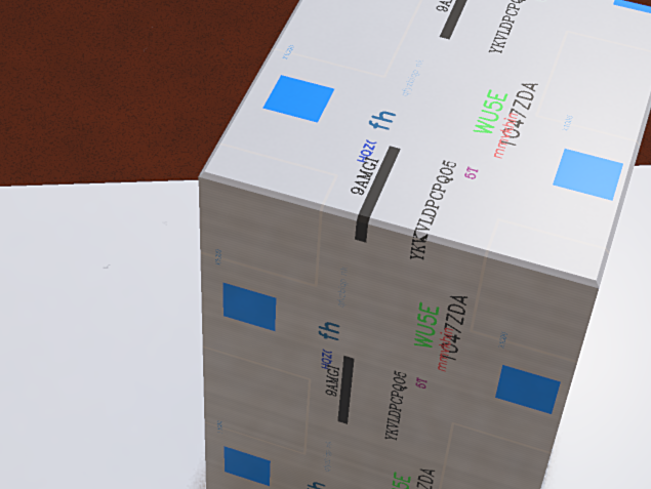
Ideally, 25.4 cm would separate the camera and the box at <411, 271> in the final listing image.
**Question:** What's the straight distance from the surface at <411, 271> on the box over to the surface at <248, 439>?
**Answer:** Somewhere around 7 cm.

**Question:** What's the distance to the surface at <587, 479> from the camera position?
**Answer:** It's 34.8 cm away.

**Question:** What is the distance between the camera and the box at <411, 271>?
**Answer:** It's 24 cm away.

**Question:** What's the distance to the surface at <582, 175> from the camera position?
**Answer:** Roughly 24.4 cm.

